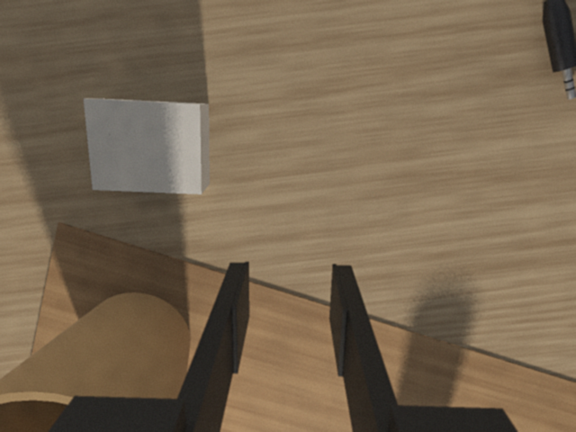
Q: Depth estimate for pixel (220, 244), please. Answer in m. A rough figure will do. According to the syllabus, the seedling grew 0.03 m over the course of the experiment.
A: ~0.19 m
